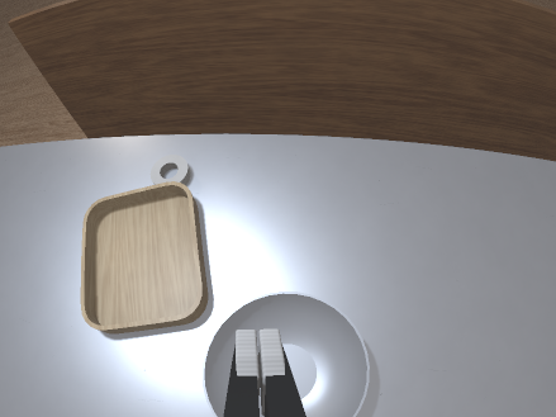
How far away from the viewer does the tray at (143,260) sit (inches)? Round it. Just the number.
20
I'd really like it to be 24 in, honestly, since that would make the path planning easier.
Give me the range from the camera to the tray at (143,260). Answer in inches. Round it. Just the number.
20
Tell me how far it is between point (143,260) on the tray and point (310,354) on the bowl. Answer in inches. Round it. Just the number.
11
